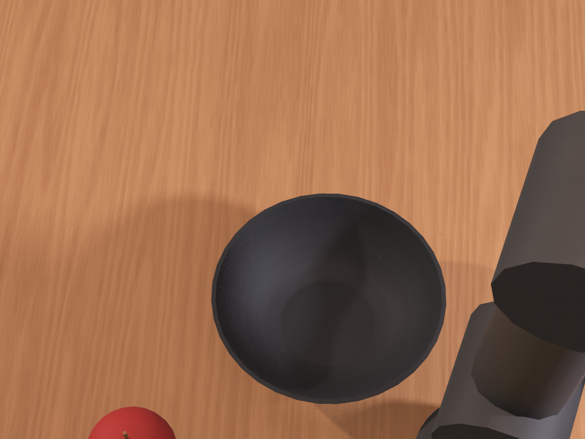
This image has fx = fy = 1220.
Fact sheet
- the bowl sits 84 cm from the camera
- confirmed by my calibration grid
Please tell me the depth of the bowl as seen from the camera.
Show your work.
Depth = 84.0 cm (given)
Answer: 84.0 cm
